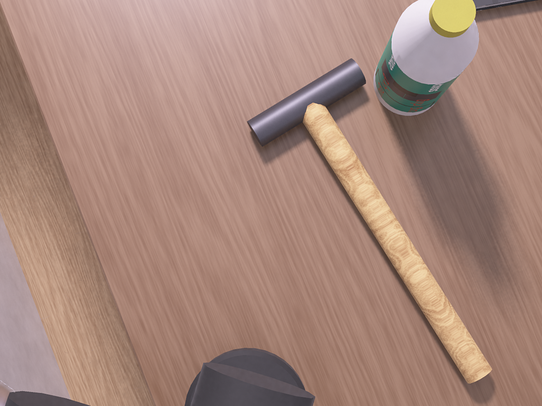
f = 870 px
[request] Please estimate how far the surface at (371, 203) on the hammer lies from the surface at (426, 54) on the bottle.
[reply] About 6.6 inches.
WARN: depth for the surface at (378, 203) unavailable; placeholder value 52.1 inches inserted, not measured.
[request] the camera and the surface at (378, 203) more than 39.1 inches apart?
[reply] No.
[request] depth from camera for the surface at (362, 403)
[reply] About 30.2 inches.
